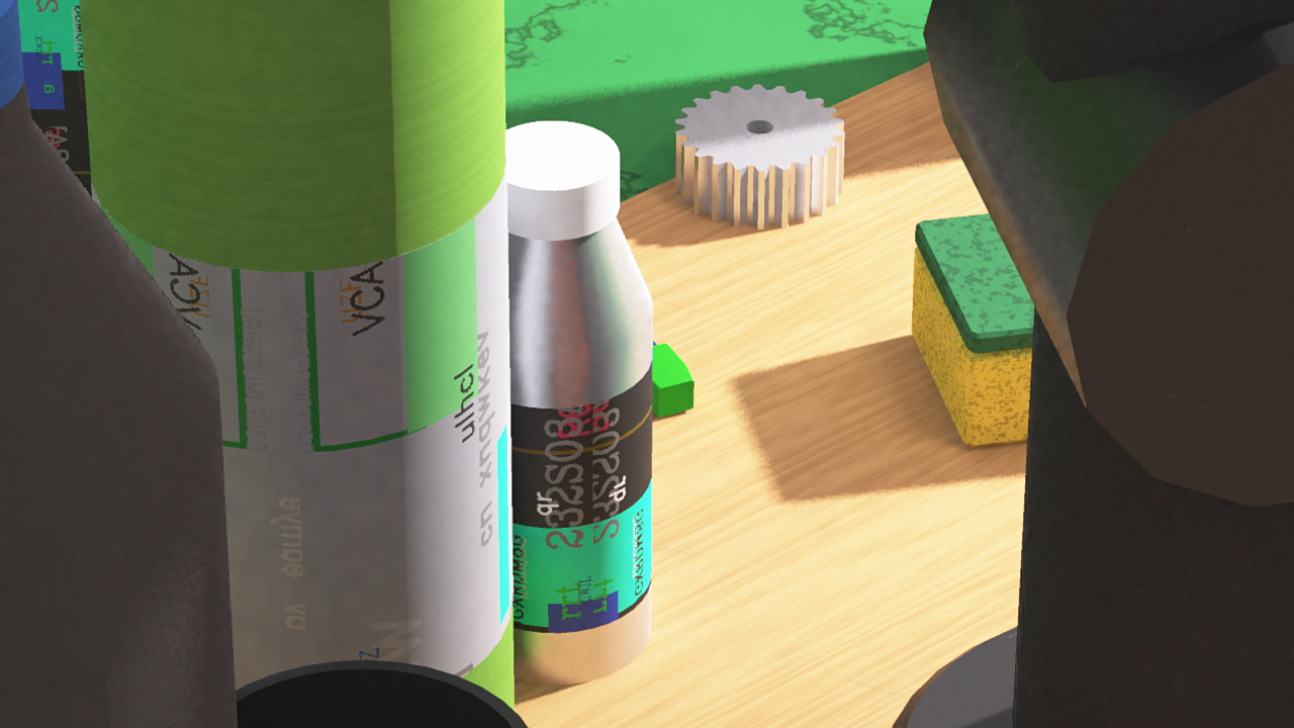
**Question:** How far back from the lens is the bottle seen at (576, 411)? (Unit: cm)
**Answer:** 112.5 cm.

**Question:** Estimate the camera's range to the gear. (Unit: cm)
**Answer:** 133.1 cm.

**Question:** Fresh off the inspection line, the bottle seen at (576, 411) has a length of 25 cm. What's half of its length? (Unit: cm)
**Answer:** 12.5 cm.

